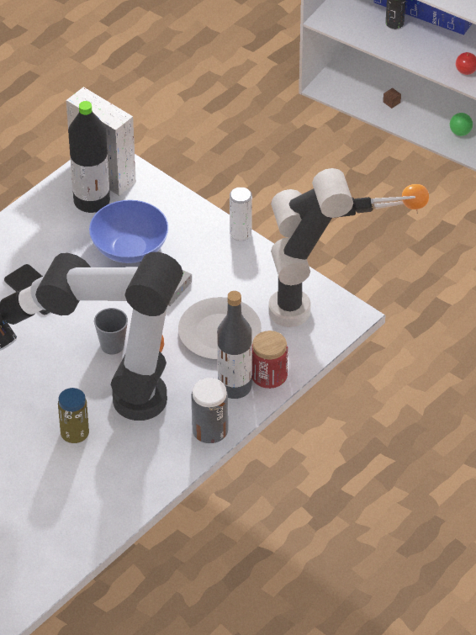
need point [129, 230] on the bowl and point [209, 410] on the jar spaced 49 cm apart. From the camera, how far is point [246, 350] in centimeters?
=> 517 cm
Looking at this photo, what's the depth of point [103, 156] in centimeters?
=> 555 cm
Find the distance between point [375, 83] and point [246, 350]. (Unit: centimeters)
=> 195 cm
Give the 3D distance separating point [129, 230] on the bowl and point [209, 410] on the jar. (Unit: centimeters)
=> 68 cm
